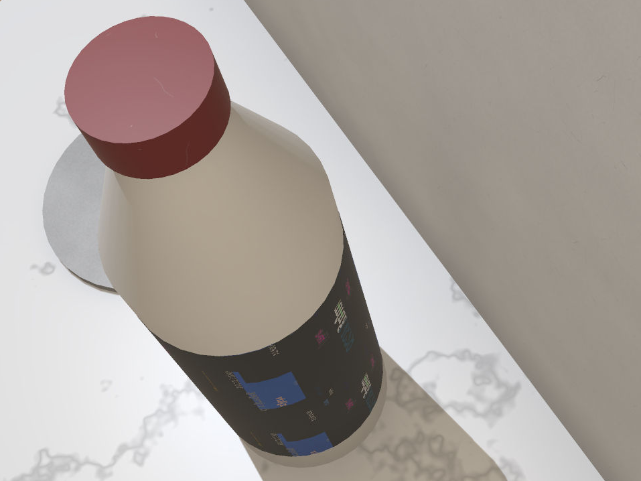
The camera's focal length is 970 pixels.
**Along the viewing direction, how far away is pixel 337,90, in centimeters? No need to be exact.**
36 cm

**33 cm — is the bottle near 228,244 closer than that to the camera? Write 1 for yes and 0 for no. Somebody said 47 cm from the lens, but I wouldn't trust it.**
1

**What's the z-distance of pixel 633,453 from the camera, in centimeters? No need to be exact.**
27 cm

